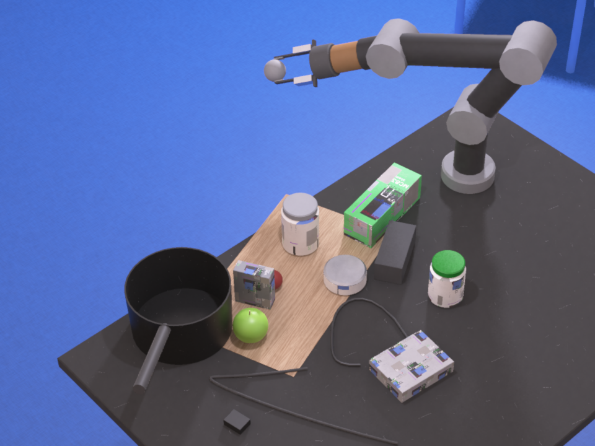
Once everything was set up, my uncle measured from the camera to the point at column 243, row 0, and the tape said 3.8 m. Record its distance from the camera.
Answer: 3.8 m
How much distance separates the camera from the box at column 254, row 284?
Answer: 2.11 m
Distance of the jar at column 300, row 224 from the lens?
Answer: 2.17 m
